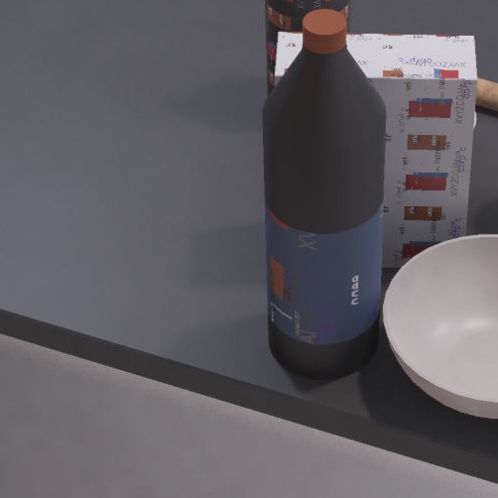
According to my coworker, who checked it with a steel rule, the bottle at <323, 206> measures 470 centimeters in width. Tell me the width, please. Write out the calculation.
470 centimeters can't be right, so I'll go by the picture.
Distance from the camera: about 120.9 cm
Edges: (265, 194), (383, 194)
Span in the image = 383 - 265 = 118 px
Focal length: about 1680 px
True span = distance from the camera * span in the image / focal length = 120.9 * 118 / 1680 = 8.5 cm
